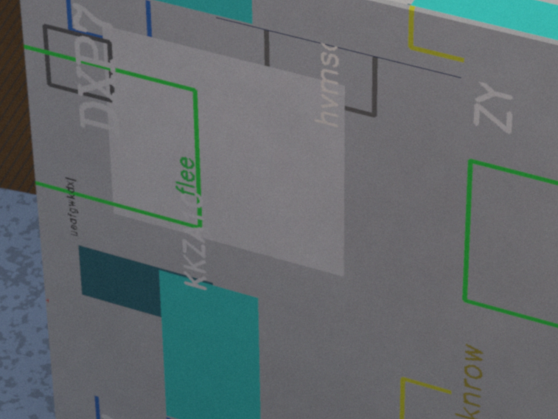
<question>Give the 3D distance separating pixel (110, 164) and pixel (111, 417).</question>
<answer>0.093 metres</answer>
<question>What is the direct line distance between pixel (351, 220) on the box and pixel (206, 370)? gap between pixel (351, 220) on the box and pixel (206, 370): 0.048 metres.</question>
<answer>0.048 metres</answer>
